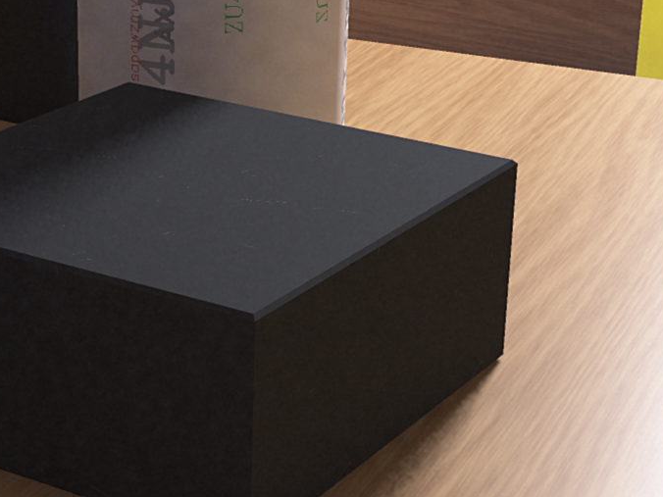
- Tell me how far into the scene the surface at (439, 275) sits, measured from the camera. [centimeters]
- around 34.3 cm
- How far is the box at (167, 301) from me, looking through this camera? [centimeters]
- around 29.6 cm
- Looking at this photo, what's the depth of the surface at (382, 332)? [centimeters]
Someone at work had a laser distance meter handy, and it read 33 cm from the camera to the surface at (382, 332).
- 33 cm
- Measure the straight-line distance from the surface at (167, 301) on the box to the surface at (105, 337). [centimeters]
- around 1.5 cm
